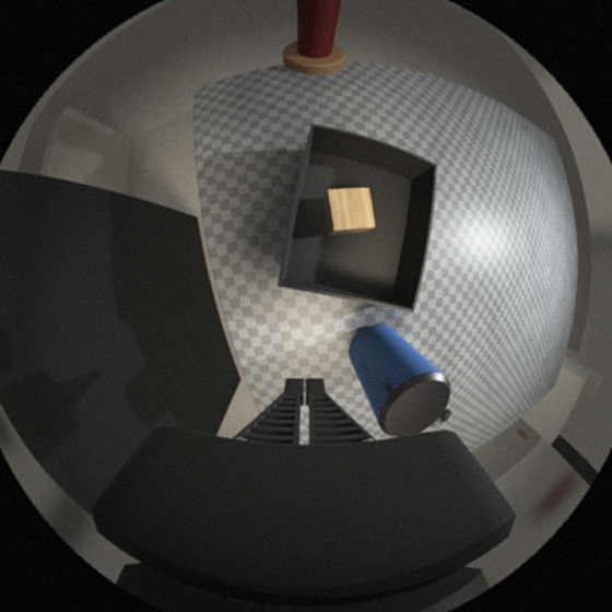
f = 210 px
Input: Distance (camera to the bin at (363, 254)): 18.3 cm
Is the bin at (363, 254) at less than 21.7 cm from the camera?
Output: Yes.
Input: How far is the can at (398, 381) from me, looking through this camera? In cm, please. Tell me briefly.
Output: The can at (398, 381) is at a depth of 11 cm.
